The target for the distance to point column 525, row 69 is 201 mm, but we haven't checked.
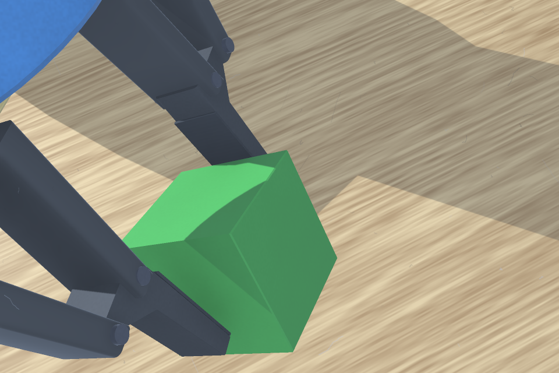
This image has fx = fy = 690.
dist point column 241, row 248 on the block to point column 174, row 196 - 42 mm.
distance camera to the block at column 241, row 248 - 180 mm.
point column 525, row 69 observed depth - 352 mm.
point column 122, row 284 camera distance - 159 mm.
